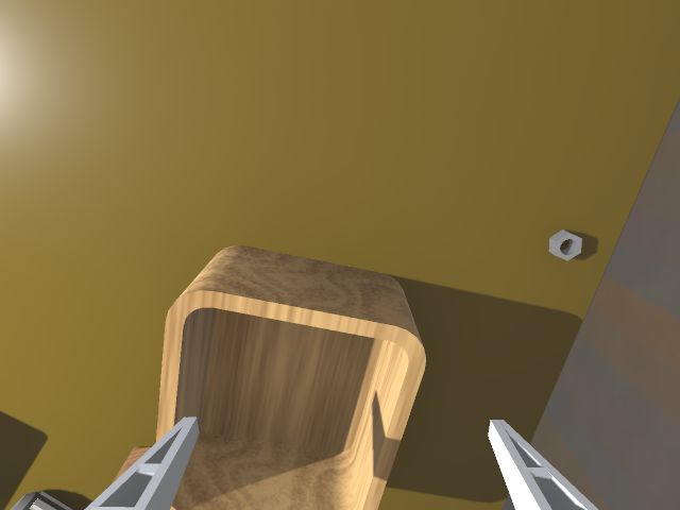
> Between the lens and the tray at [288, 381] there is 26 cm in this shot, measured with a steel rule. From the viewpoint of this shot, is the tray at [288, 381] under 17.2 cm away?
no
